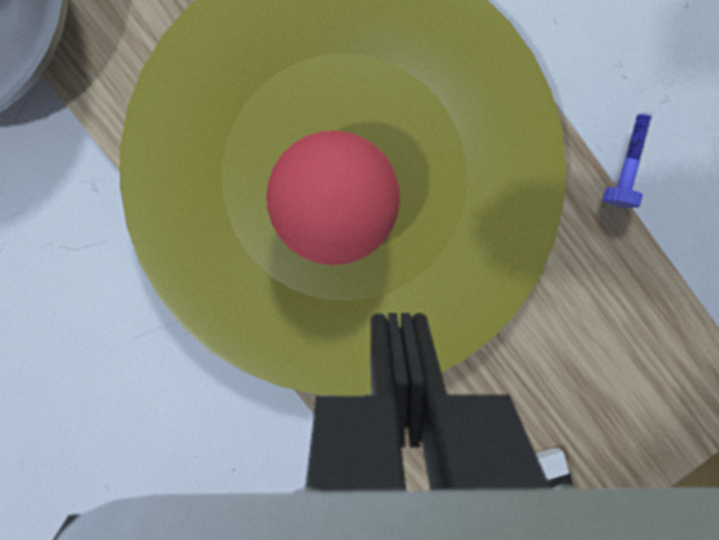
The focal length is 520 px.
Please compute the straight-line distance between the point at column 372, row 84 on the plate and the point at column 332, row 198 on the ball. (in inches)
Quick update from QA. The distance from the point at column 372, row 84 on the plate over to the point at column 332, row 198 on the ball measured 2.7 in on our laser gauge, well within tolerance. 2.7
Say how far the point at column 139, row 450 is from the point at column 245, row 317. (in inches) 3
